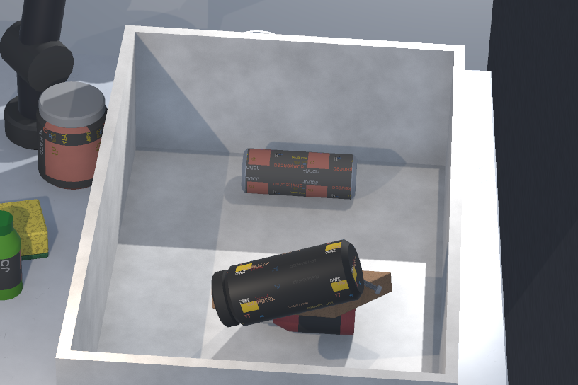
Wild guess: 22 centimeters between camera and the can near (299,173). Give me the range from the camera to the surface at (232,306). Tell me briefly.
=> The surface at (232,306) sits about 274 centimeters away.
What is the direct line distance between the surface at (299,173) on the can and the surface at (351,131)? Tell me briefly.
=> 11 centimeters or so.
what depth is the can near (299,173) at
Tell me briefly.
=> The camera is 307 centimeters from the can near (299,173).
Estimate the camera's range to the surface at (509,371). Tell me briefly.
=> 393 centimeters or so.
